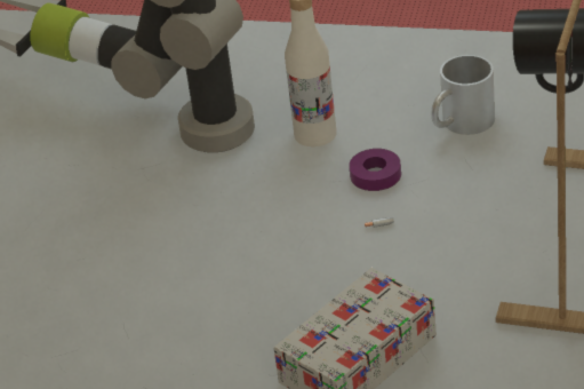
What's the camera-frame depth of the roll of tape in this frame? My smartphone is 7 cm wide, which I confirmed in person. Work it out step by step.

True size ~ 6.8 cm
Opposite edges: (350, 169), (400, 169)
Apparent size = 400 - 350 = 50 px
Focal length ~ 1820 px
Depth = focal length * true size / apparent size = 1820 * 6.8 / 50 = 247.5 cm
